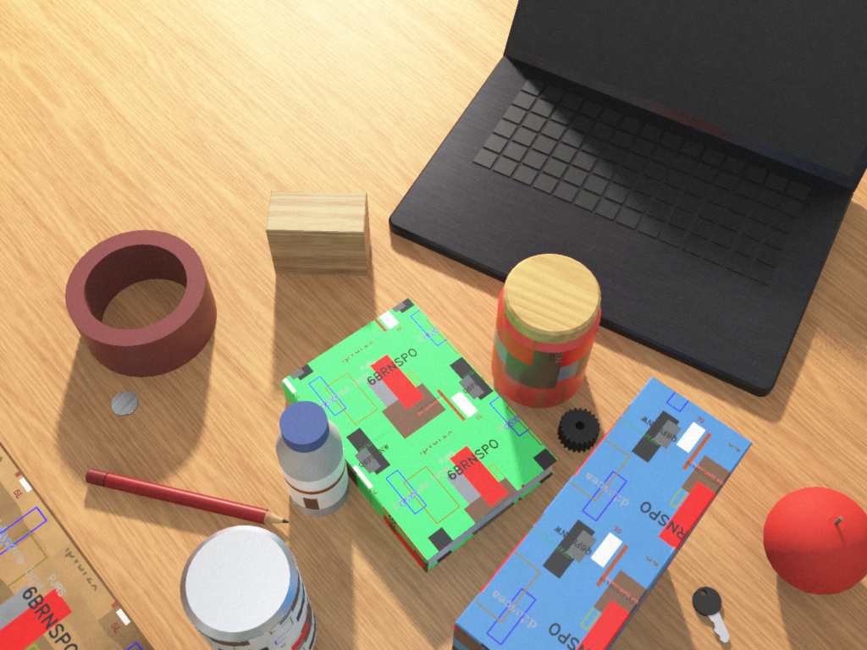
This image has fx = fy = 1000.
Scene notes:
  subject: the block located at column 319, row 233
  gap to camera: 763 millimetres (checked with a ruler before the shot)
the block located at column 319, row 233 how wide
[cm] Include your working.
Depth = 76.3 cm, as given
Opposite edges: (266, 231), (369, 234)
Size in the image = √((369 − 266)² + (234 − 231)²) = 103 px
Real size = depth × size in the image ÷ focal length = 76.3 × 103 ÷ 1000 = 7.9 cm
